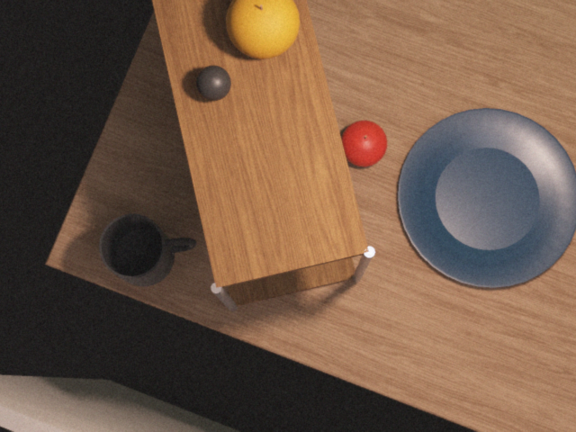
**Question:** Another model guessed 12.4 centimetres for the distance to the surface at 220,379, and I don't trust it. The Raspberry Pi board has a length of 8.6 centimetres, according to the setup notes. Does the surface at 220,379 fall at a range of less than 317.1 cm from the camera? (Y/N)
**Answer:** Y

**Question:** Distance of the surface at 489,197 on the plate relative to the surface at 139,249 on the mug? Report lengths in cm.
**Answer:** Looks like 48.7 cm.

